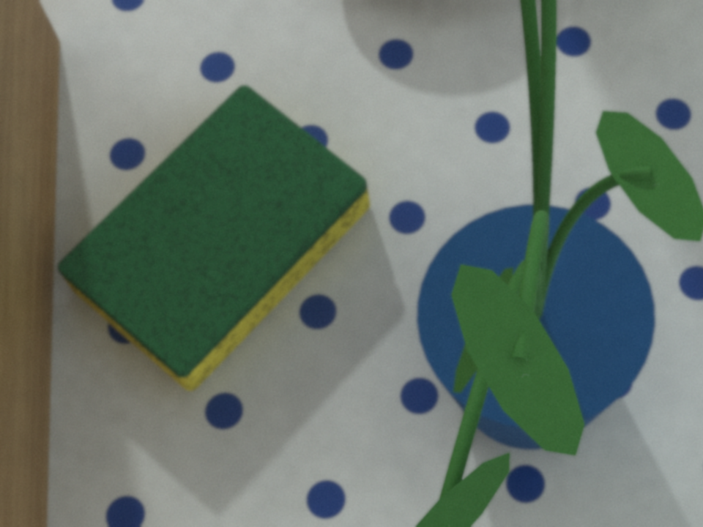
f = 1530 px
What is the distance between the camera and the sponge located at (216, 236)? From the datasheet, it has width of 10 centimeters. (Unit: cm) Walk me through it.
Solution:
Actual span = 10.0 cm (from the question)
Edge pixels: (152, 171), (283, 296)
Span in the image = √((283 − 152)² + (296 − 171)²) = 181 px
Distance from the camera = focal length × actual span / span in the image = 1530 × 10.0 / 181 = 84.5 cm
